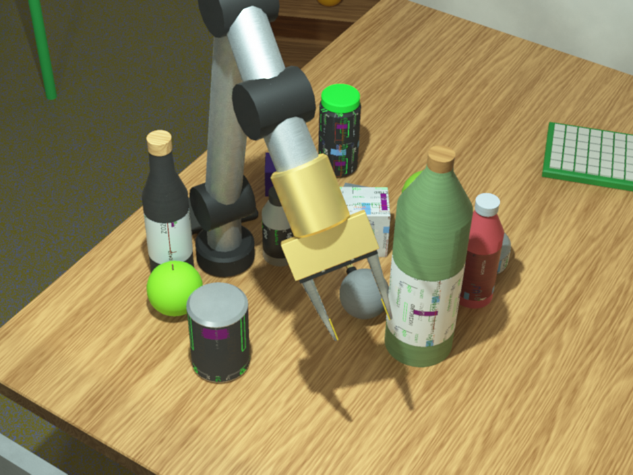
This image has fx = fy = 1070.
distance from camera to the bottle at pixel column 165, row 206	136 cm
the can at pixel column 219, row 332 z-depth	127 cm
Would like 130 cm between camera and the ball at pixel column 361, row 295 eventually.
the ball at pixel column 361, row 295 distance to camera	137 cm
